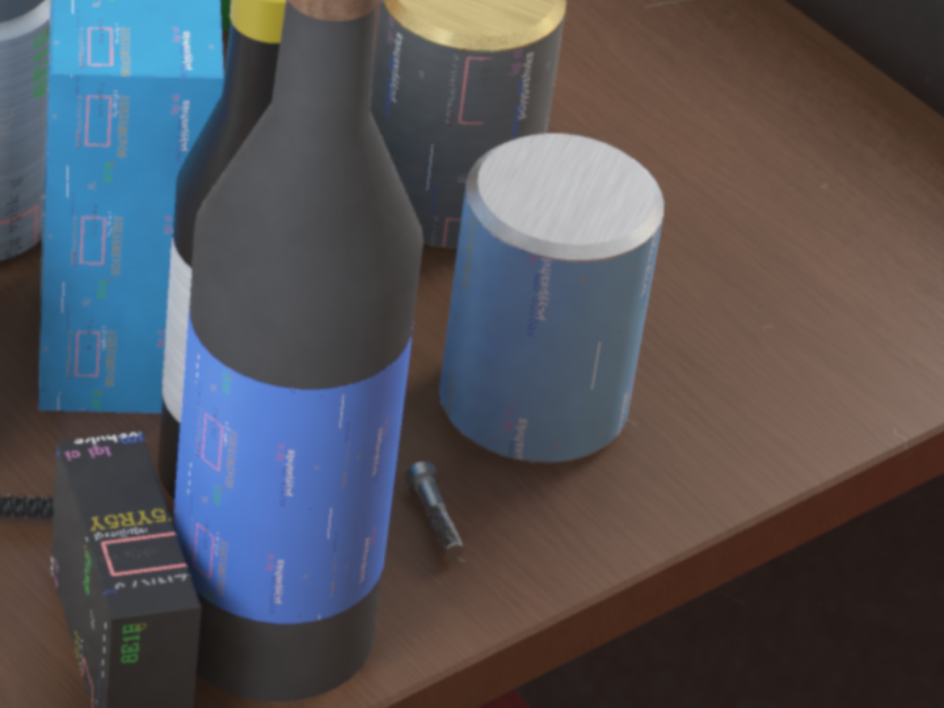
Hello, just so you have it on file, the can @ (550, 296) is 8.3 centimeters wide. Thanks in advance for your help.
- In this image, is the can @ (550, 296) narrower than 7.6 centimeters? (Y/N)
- N
